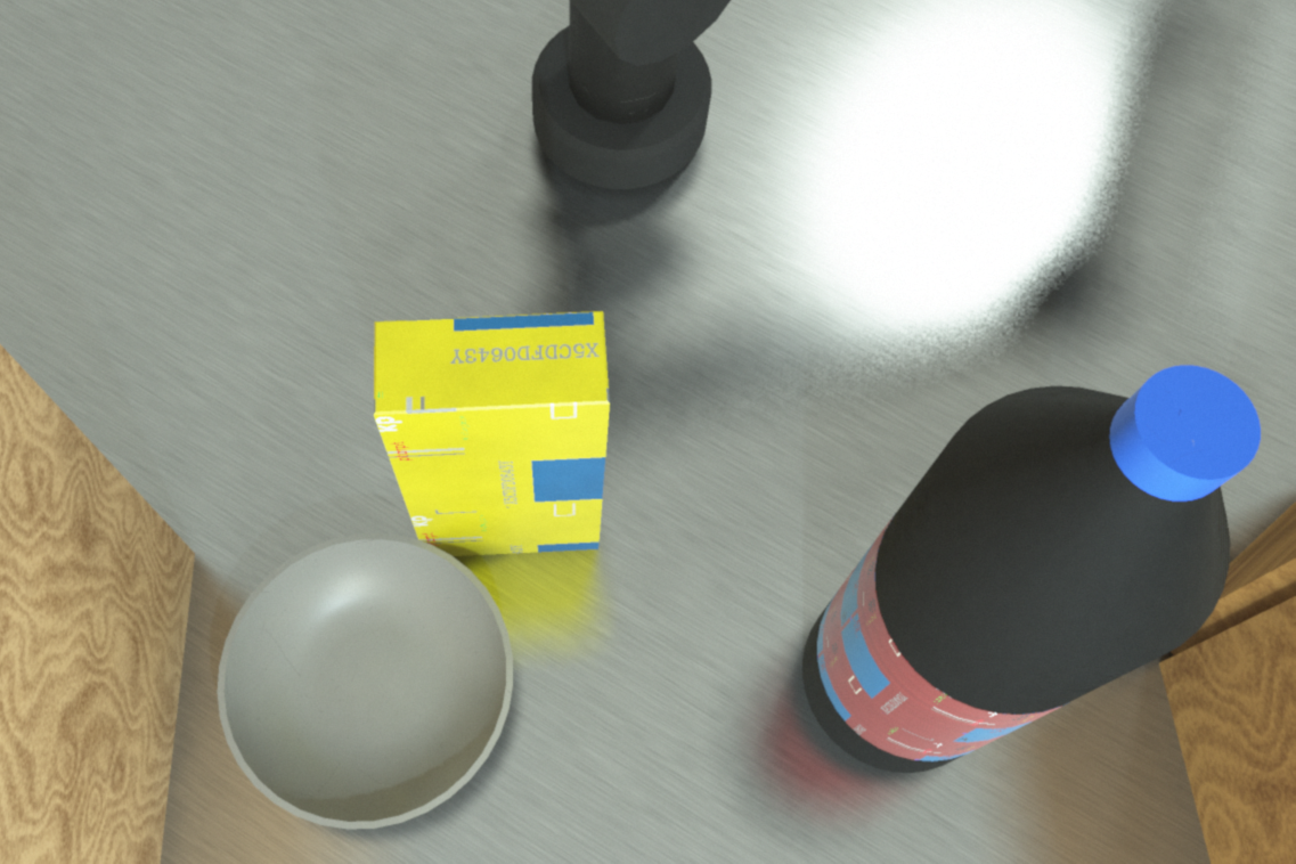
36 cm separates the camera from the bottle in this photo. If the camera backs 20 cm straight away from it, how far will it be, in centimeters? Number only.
56
